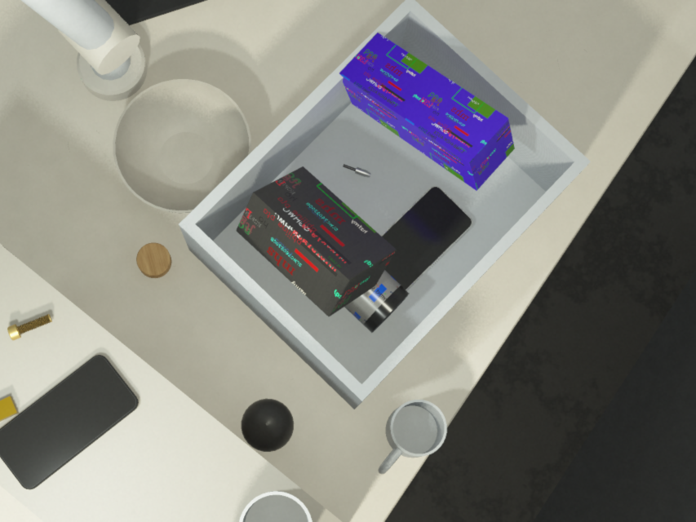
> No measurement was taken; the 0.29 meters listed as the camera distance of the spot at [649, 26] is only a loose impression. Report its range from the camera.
1.76 meters
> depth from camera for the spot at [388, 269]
1.67 meters
